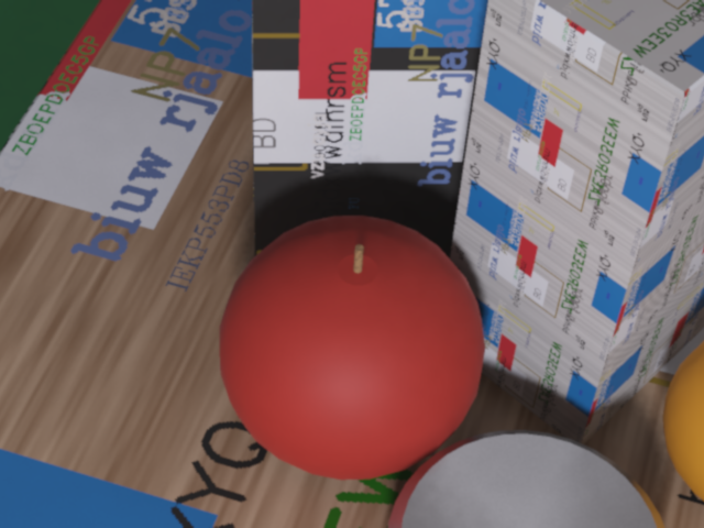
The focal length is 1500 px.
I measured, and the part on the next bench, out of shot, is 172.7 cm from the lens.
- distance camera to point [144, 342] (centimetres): 52.2
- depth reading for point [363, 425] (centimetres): 44
